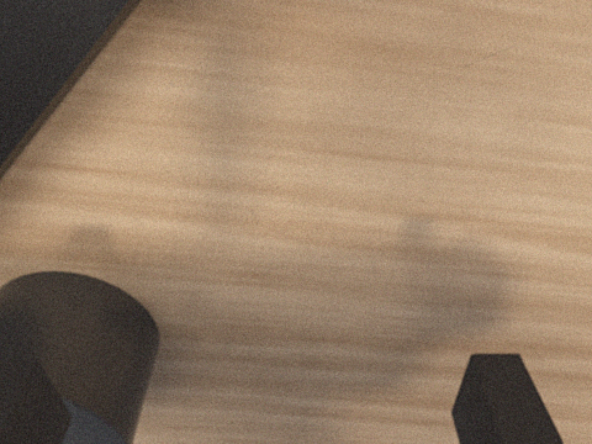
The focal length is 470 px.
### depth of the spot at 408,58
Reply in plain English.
Relative to the camera, the spot at 408,58 sits at a depth of 11.8 centimeters.

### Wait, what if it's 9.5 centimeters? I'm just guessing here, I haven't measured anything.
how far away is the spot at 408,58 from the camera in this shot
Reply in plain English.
Along the camera's viewing axis, the spot at 408,58 is 11.8 centimeters out.

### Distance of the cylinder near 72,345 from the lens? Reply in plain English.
The distance between the lens and the cylinder near 72,345 is 13.6 centimeters.

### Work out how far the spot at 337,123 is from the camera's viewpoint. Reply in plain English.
Along the camera's viewing axis, the spot at 337,123 is 12.8 centimeters out.

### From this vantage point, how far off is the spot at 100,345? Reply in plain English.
The spot at 100,345 is at a depth of 14.2 centimeters.

